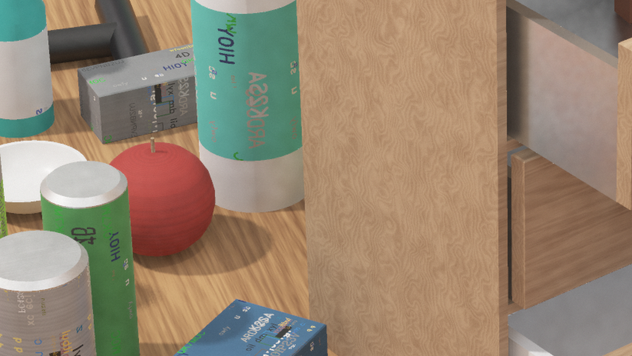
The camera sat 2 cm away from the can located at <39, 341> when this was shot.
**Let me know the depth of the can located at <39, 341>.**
2 cm can't be right. It looks like about 2 meters.

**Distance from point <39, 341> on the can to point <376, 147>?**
0.23 meters.

